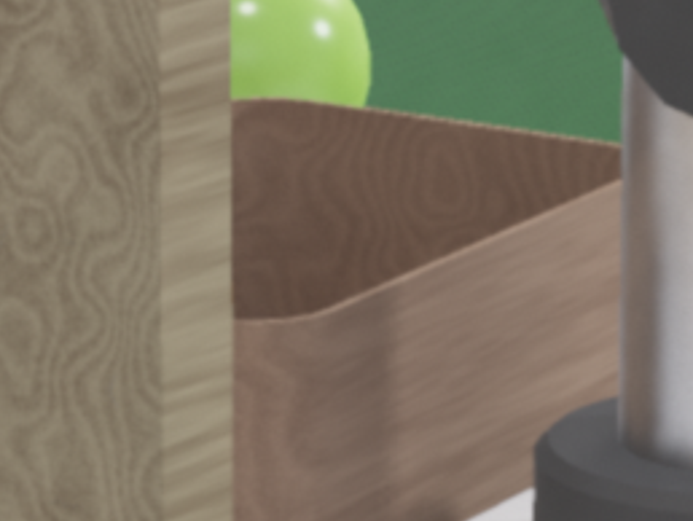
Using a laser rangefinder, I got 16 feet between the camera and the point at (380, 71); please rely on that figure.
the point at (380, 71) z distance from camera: 16 feet.
